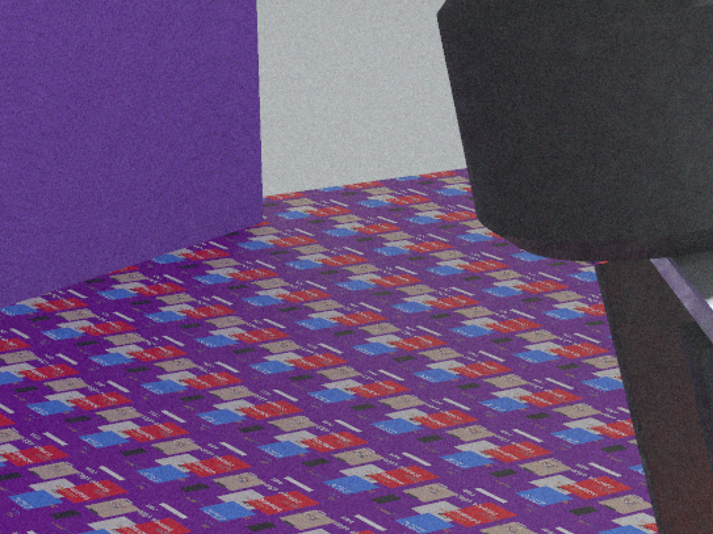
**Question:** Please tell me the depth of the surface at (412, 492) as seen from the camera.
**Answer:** 390.4 centimetres

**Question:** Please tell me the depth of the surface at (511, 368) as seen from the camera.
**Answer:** 457.1 centimetres

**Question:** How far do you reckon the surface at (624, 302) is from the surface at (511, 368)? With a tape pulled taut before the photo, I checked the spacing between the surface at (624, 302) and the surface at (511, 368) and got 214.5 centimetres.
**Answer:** 214.5 centimetres

